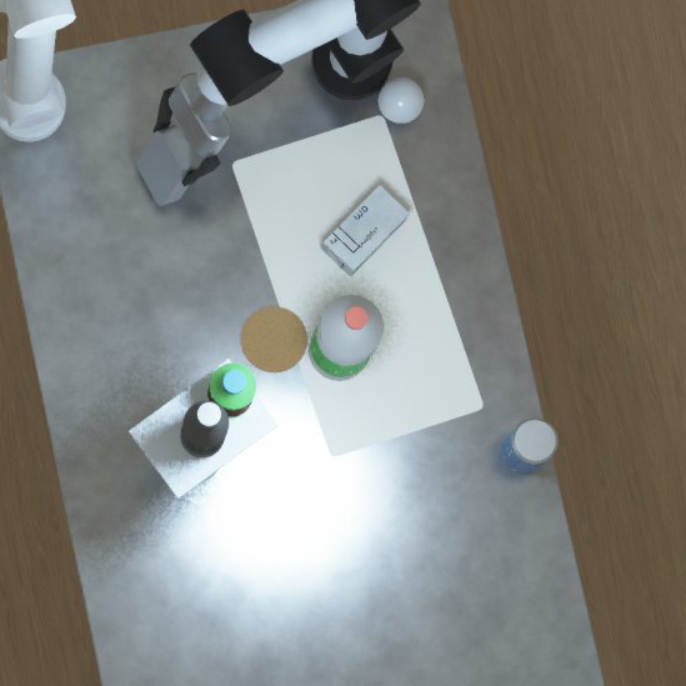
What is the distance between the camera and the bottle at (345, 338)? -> 4.61m
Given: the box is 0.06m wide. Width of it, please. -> 0.06m
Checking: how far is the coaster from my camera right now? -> 4.63m
